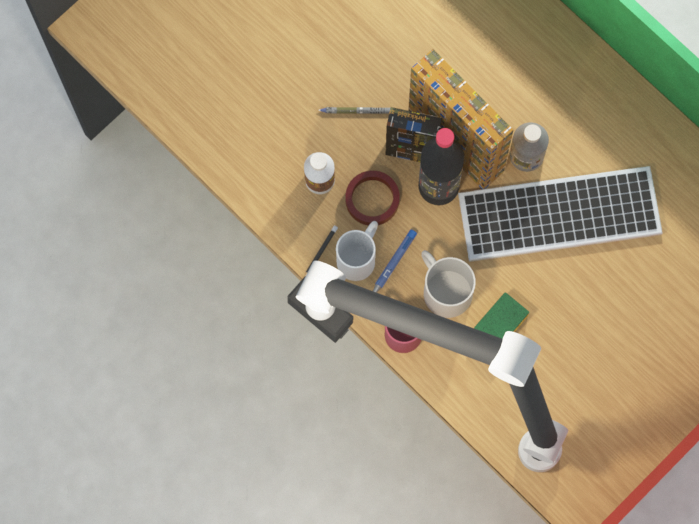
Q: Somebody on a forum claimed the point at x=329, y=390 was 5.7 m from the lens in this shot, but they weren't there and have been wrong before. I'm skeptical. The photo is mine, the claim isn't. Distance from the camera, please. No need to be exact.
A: 4.3 m.
